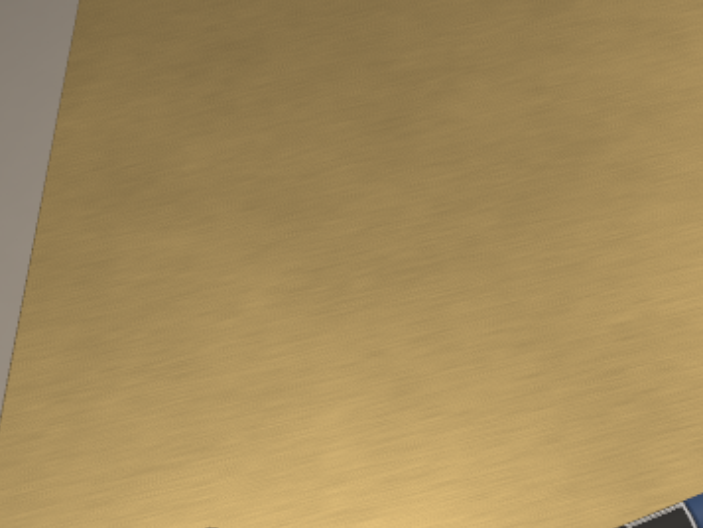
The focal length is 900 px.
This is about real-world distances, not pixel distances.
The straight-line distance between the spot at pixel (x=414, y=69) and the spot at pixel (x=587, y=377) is 206 millimeters.
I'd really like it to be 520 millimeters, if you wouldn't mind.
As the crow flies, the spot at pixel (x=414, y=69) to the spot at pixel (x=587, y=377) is 206 millimeters.
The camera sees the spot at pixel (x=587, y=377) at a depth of 339 millimeters.
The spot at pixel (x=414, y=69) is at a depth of 472 millimeters.
